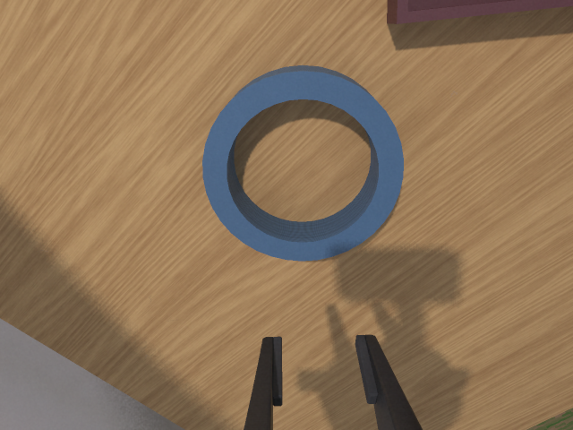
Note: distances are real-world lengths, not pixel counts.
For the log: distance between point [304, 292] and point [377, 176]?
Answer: 99 millimeters.
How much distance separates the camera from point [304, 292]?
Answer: 256 millimeters.
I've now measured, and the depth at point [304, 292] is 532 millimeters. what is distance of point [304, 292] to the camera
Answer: 532 millimeters.
